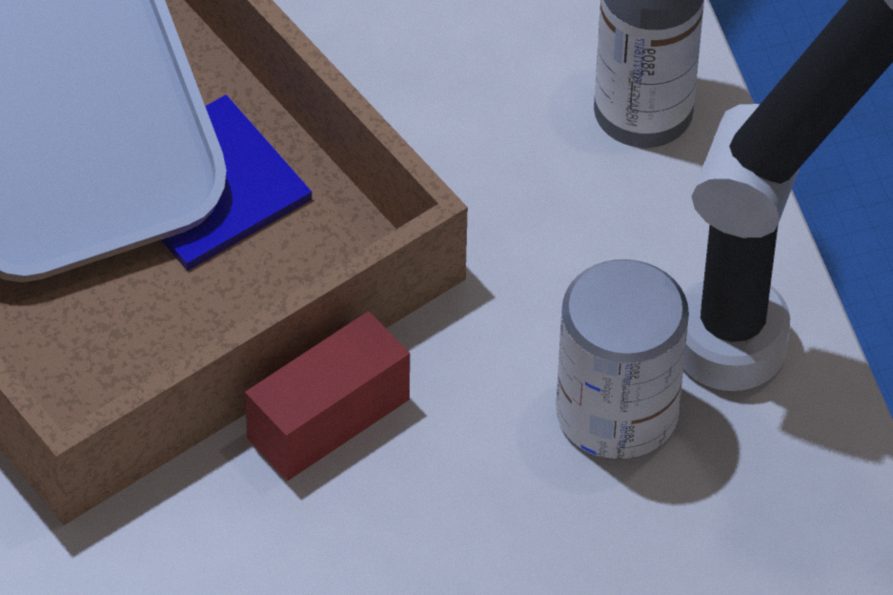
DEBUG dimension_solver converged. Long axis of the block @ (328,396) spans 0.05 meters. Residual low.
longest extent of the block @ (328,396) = 0.05 meters.
